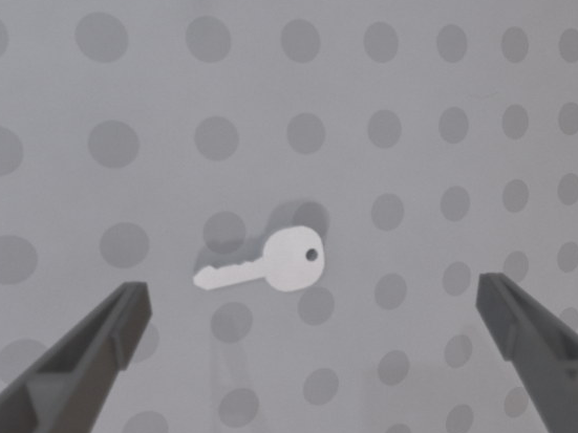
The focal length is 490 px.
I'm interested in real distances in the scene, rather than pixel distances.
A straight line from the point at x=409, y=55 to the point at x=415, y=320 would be 0.09 m long.
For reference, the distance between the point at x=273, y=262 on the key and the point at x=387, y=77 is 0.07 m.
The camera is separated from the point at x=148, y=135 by 0.14 m.
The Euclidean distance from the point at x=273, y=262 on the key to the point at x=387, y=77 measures 0.07 m.
